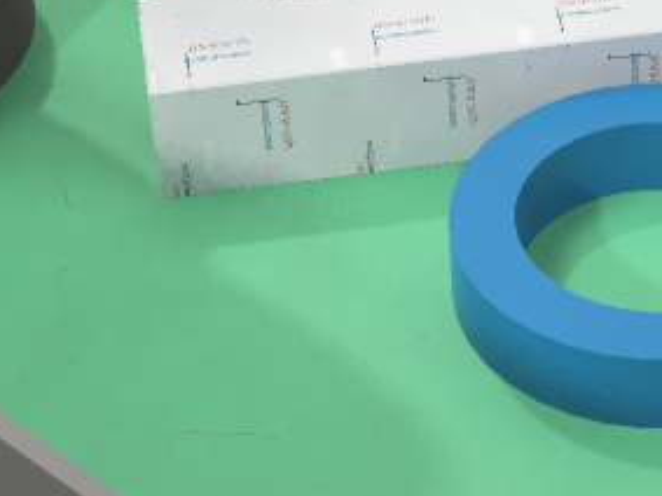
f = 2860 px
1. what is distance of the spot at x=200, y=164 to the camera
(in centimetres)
79
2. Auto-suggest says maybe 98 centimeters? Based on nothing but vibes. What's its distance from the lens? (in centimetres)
79
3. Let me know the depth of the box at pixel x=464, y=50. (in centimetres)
78
